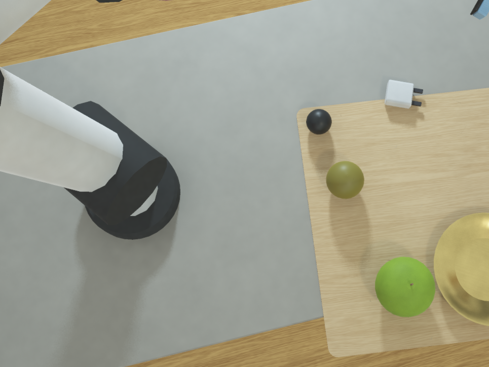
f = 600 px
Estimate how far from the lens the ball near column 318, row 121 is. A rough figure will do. ~91 centimeters.
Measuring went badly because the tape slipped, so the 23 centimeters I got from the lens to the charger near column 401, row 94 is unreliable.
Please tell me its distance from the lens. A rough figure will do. ~95 centimeters.
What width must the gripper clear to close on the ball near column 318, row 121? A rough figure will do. ~4 centimeters.
